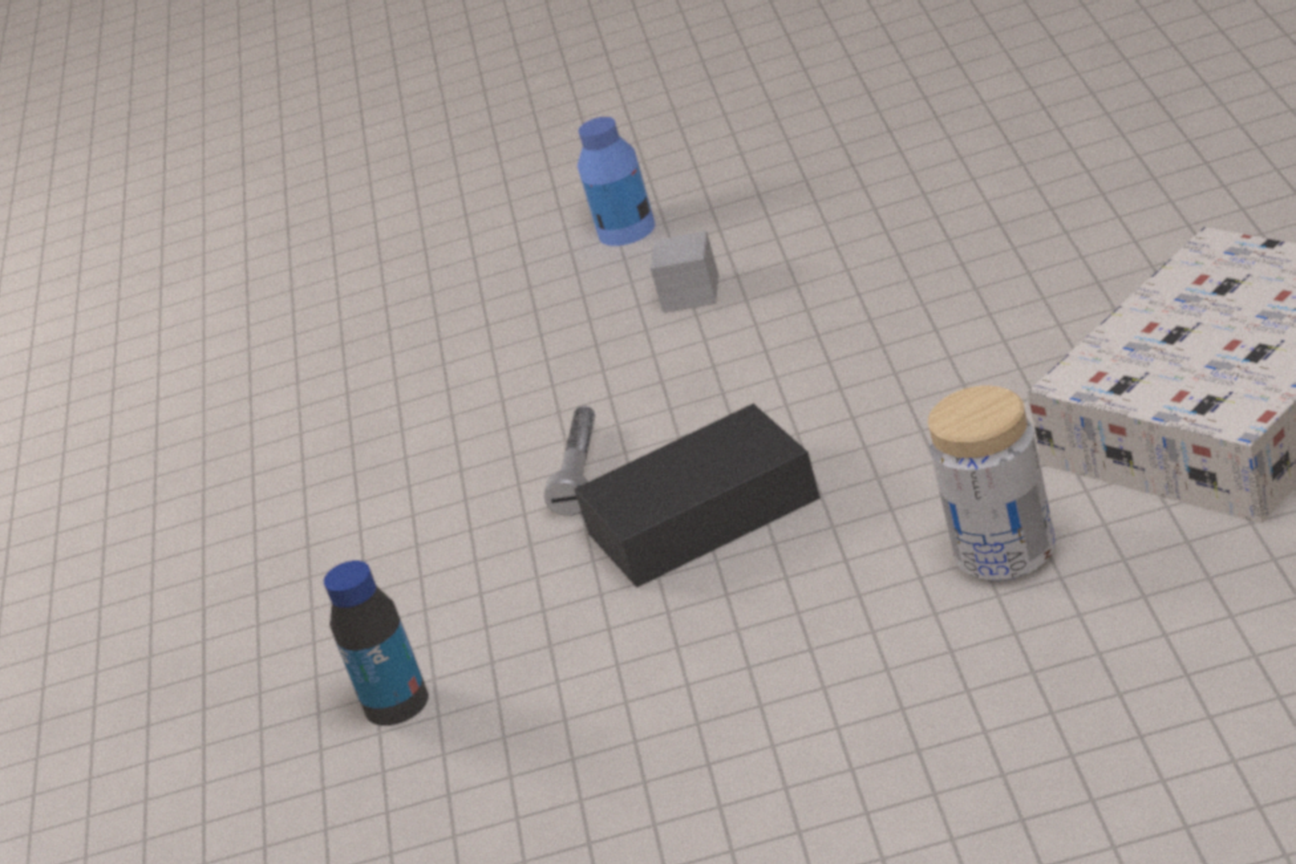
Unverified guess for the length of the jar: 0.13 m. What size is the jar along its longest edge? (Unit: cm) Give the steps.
Depth ≈ 152.7 cm
Endpoints: (970, 388), (1012, 577)
Size in pixels = √((1012 - 970)² + (577 - 388)²) = 194 px
Focal length ≈ 2570 px
Real size = depth · size in pixels / focal length = 152.7 · 194 / 2570 = 11.5 cm
